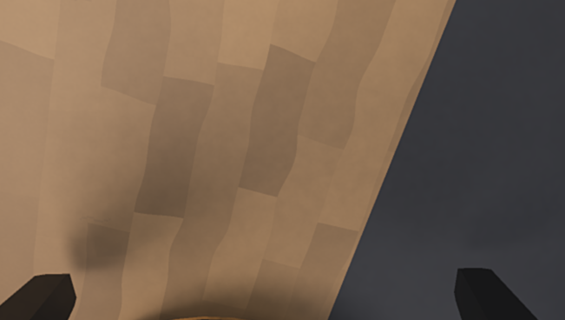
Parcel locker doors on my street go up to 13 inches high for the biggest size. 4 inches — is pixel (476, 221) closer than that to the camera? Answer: No
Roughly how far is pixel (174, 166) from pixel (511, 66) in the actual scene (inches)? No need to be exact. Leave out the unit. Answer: 3
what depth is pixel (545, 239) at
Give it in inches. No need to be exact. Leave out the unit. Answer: 5
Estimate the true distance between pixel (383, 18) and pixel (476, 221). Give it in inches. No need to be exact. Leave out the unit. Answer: 2
